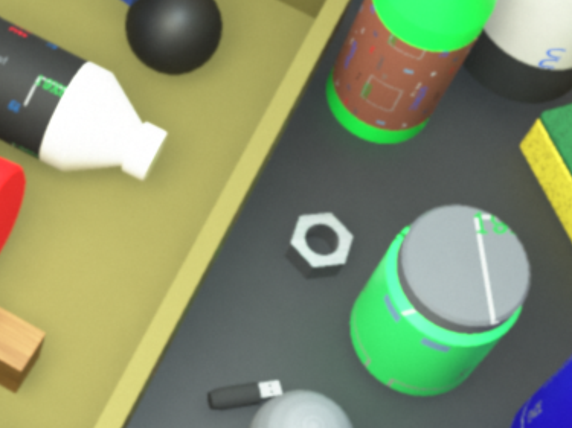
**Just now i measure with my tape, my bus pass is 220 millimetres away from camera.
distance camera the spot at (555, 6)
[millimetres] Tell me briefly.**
Roughly 942 millimetres.

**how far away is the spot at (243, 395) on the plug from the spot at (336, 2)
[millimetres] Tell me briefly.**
About 231 millimetres.

